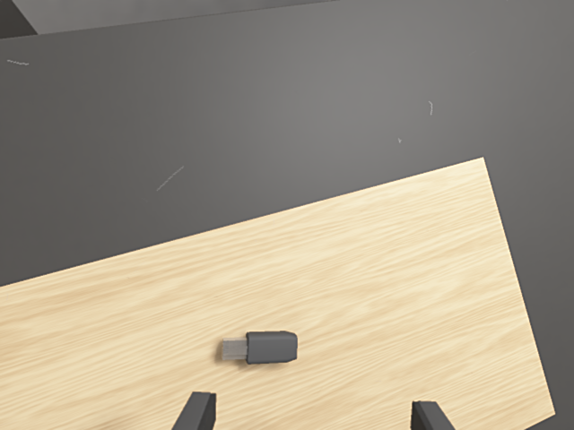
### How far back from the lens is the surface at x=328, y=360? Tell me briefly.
Around 251 millimeters.

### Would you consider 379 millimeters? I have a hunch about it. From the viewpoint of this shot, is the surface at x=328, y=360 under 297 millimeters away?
Yes.

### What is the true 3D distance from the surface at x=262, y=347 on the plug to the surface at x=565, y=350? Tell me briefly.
approx 251 millimeters

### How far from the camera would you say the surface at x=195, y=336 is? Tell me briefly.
Somewhere near 232 millimeters.

